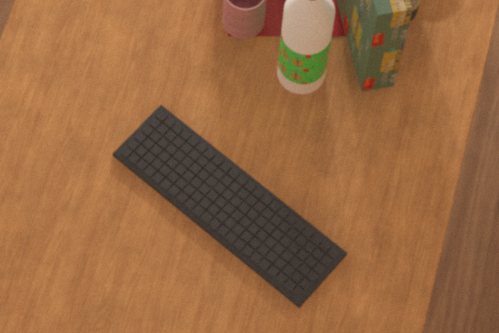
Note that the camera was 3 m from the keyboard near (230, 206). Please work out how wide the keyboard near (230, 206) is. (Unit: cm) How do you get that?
Depth = 300.0 cm, as given
Endpoints: (206, 232), (251, 177)
Span in pixels = √((251 − 206)² + (232 − 177)²) = 71 px
Focal length ≈ 1690 px
Physical span = depth × span in pixels / focal length = 300.0 × 71 / 1690 = 12.6 cm
